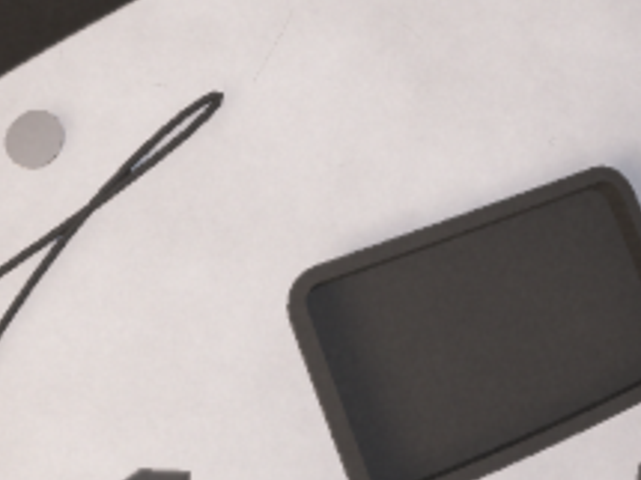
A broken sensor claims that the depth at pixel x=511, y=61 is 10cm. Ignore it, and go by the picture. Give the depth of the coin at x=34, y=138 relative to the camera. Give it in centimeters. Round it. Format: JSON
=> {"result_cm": 25}
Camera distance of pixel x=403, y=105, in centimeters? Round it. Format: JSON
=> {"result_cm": 26}
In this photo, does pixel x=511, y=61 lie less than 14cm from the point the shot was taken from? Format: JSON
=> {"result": false}
